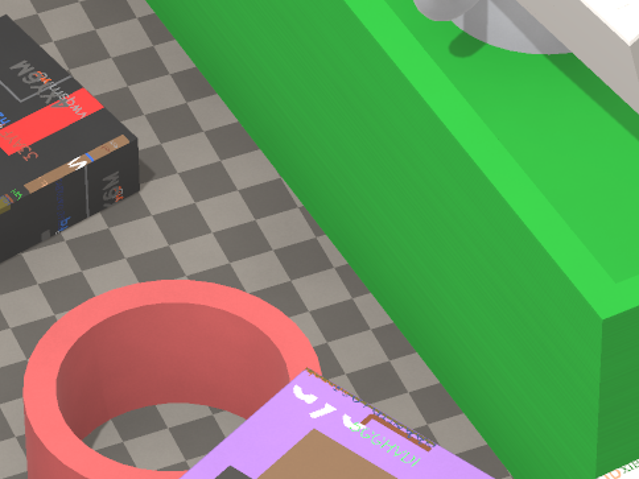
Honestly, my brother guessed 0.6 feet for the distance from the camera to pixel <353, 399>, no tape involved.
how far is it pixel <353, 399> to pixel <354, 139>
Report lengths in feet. 0.5
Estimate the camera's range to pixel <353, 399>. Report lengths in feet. 5.8
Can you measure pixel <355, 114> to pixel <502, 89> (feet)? 0.4
